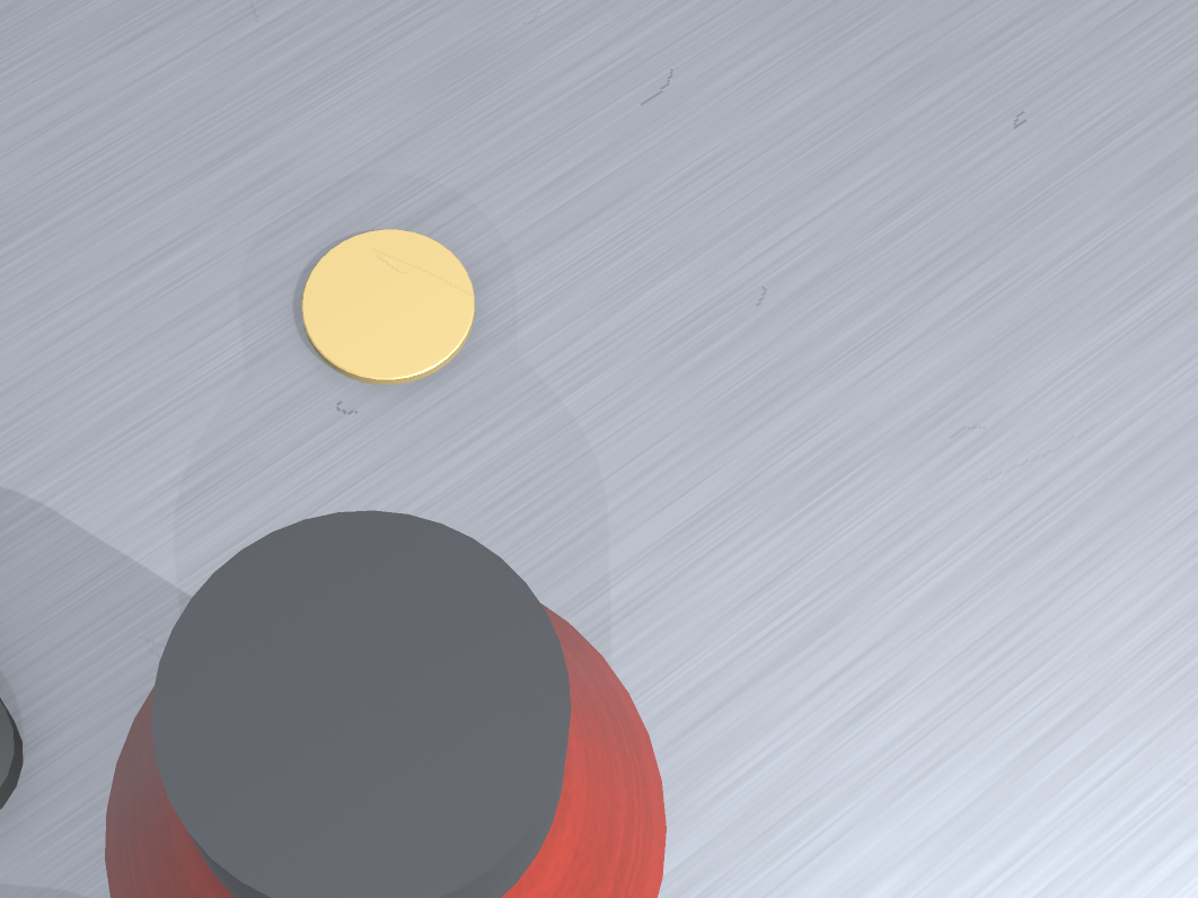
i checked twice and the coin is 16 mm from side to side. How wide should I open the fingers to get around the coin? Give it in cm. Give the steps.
True size: about 1.6 cm (given)
Answer: 1.6 cm
